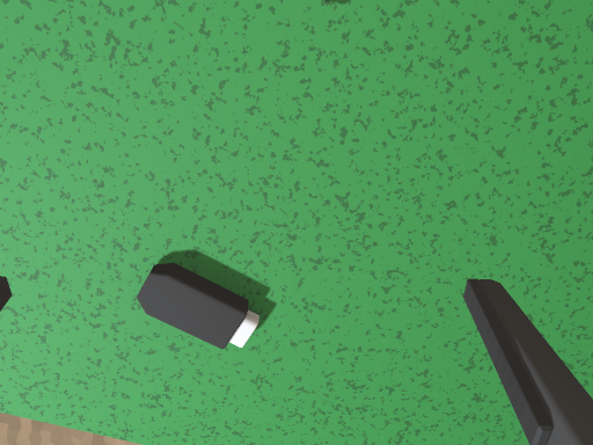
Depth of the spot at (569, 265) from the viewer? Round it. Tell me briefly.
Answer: Around 20 cm.
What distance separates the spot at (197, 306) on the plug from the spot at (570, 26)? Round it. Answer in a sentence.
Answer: That's roughly 16 cm.
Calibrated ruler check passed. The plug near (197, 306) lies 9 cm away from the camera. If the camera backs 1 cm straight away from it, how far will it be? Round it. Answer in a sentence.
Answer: That comes to 10 cm.
